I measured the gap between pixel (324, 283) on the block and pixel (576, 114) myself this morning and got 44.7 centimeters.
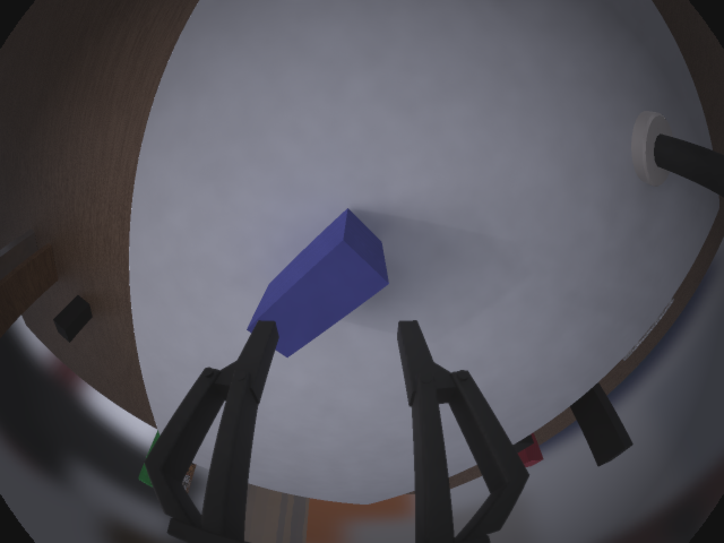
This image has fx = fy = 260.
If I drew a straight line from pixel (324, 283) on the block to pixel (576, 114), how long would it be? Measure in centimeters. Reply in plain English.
44.7 centimeters, as you mentioned.
